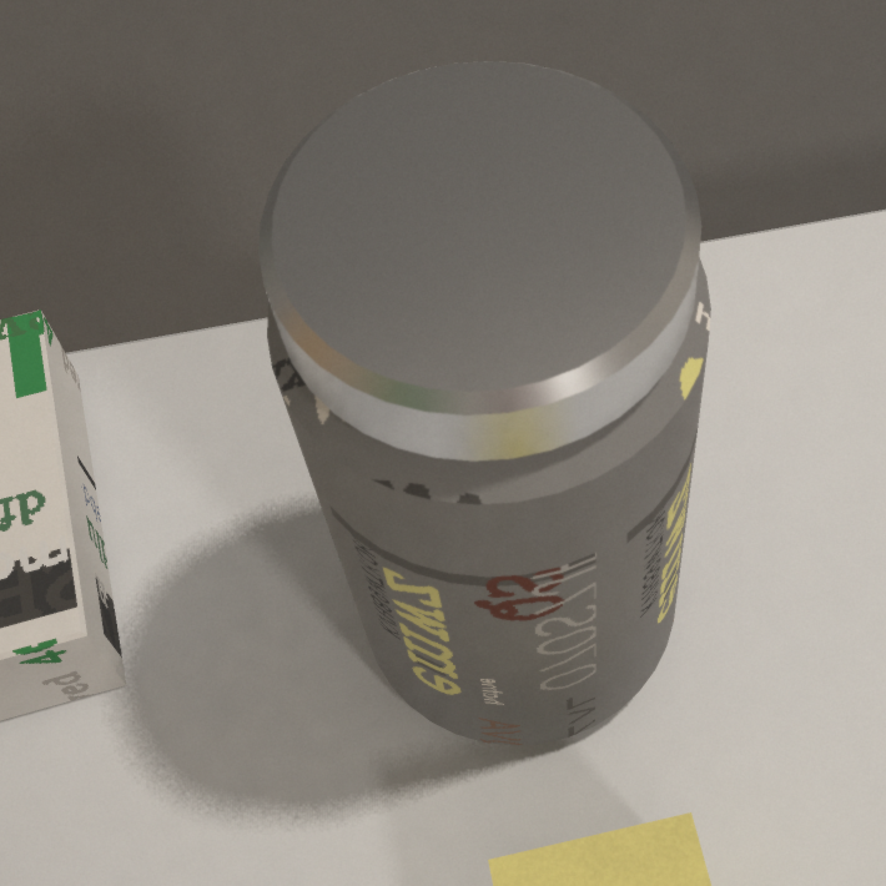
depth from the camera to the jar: 0.168 meters.
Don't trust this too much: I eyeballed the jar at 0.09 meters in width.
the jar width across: 0.054 meters.
